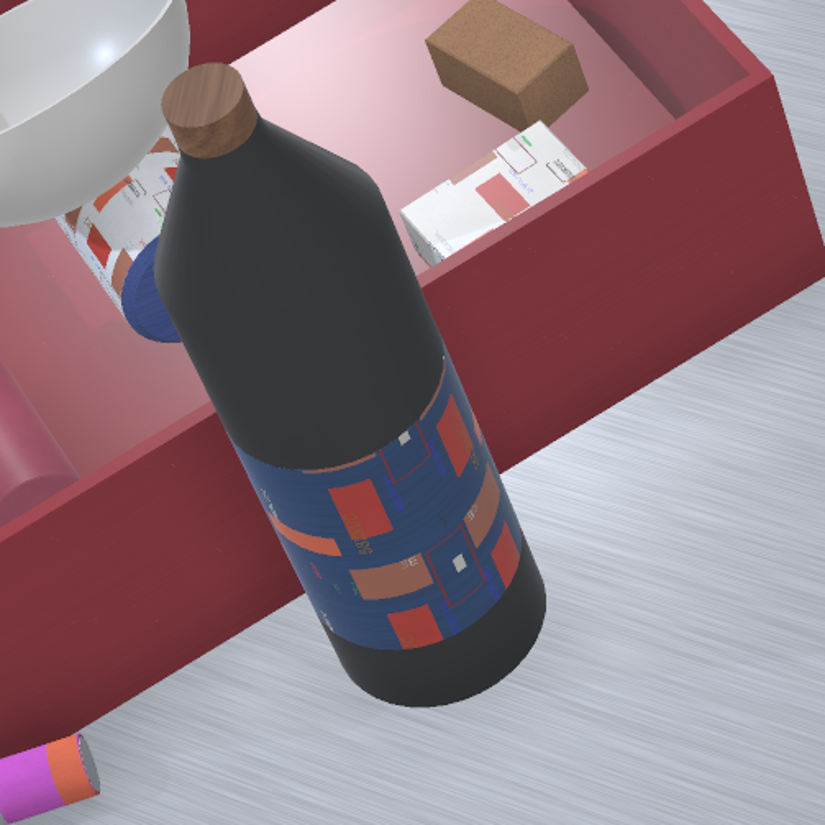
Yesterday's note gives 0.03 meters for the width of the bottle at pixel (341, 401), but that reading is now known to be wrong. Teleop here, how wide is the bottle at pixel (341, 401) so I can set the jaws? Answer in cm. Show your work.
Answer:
Distance from the camera: about 150.1 cm
Edge pixels: (228, 432), (439, 330)
Apparent span = sqrt((439 - 228)^2 + (432 - 330)^2) = 234 px
Focal length: about 4090 px
Actual span = distance from the camera * apparent span / focal length = 150.1 * 234 / 4090 = 8.6 cm
